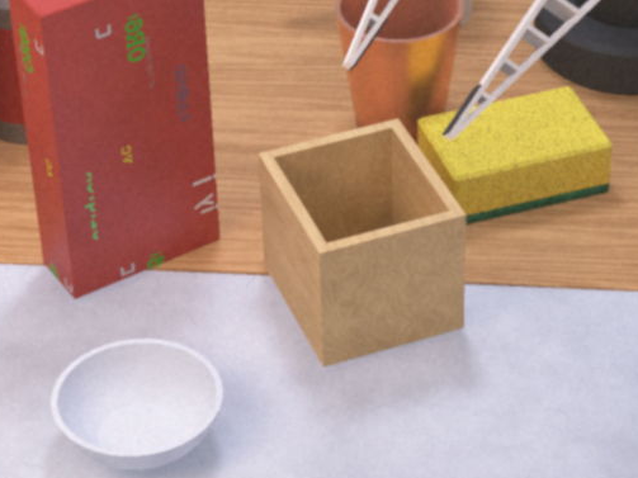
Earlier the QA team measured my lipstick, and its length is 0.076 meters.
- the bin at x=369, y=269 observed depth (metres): 1.167
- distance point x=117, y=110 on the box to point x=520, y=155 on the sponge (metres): 0.236
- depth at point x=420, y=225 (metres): 1.163
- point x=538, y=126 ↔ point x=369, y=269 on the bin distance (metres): 0.182
